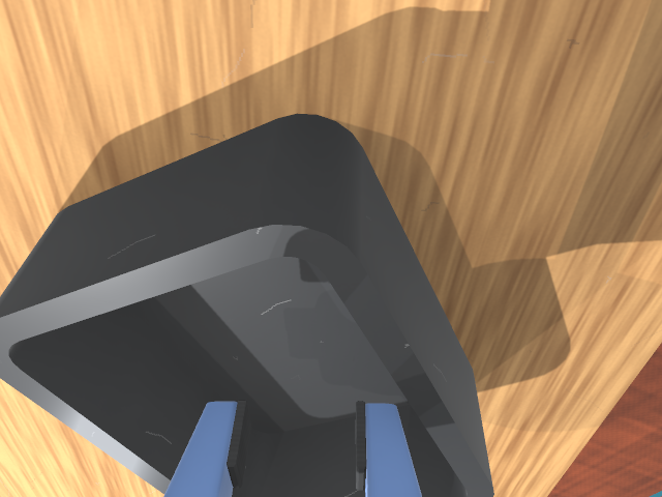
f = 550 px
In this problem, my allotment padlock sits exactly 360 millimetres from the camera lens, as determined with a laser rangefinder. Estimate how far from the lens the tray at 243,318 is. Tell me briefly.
The tray at 243,318 is at a depth of 152 millimetres.
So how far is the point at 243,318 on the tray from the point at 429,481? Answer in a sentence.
As the crow flies, the point at 243,318 on the tray to the point at 429,481 is 70 millimetres.
